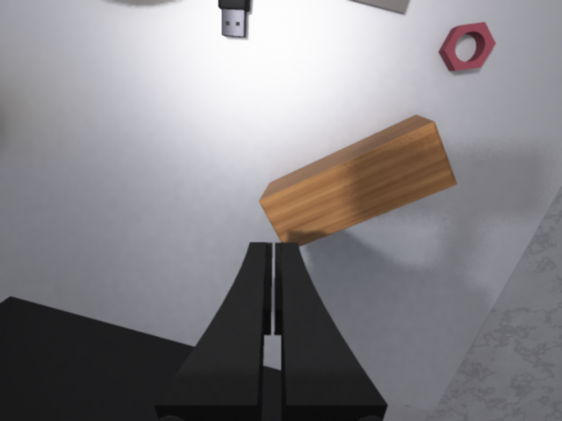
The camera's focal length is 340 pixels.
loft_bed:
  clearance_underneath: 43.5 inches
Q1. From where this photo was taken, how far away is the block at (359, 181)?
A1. 6.2 inches

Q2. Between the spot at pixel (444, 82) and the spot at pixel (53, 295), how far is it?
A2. 11.9 inches

